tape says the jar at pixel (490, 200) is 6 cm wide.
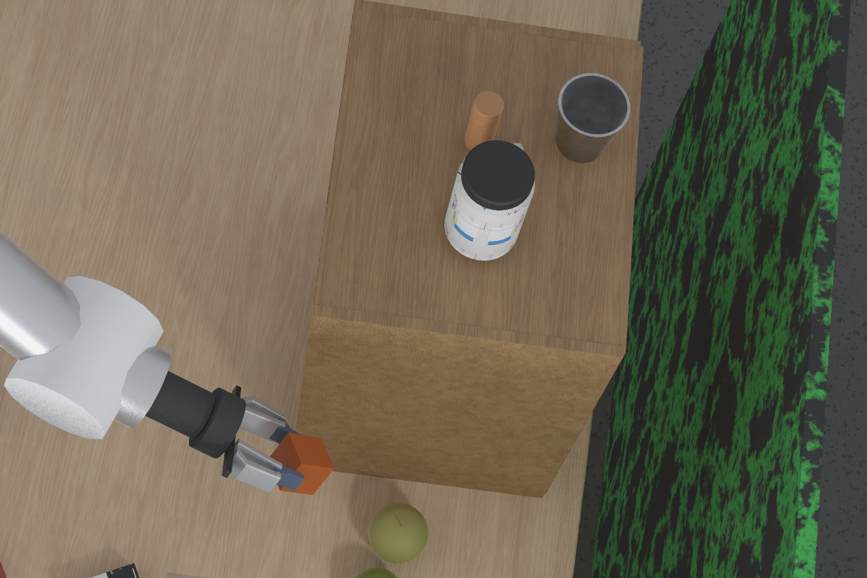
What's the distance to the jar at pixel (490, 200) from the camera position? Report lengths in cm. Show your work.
Physical span ~ 6.0 cm (as stated)
Endpoints: (453, 188), (526, 212)
Span in pixels = sqrt((526 - 453)**2 + (212 - 188)**2) = 77 px
Focal length ~ 1820 px
Depth = focal length * physical span / span in pixels = 1820 * 6.0 / 77 = 141.8 cm
